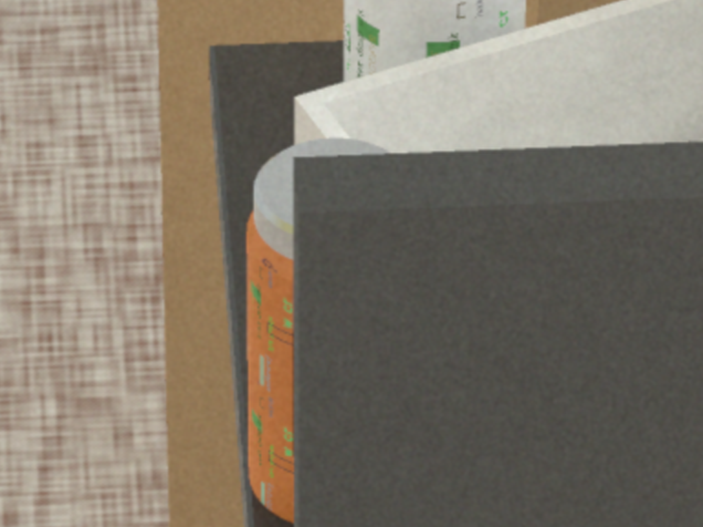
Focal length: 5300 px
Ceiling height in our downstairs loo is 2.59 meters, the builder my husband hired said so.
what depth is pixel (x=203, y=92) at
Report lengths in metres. About 2.48 m.
